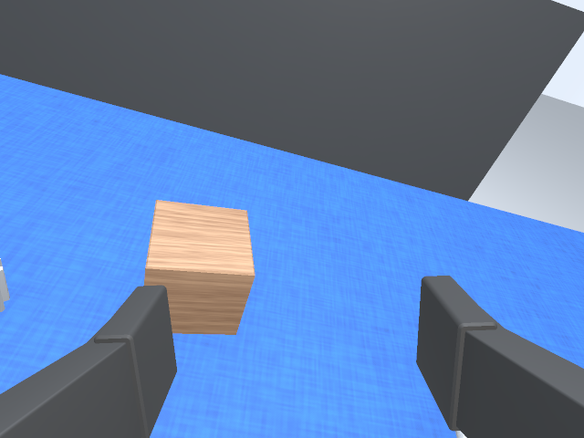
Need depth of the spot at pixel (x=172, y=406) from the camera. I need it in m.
0.148 meters.

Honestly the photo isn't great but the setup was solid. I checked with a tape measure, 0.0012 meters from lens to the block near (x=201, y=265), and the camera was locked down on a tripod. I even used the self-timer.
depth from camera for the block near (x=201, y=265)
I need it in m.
I think there's been a mix-up: it looks like 0.151 meters, not 0.0012 meters.

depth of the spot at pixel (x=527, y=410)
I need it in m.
0.068 meters.

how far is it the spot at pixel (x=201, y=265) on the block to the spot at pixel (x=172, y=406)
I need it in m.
0.053 meters.

